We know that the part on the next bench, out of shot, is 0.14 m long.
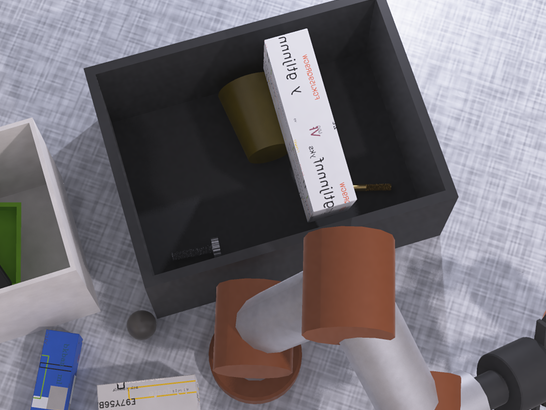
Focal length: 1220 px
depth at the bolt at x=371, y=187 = 1.66 m
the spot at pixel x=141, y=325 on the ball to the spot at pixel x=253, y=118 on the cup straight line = 0.31 m
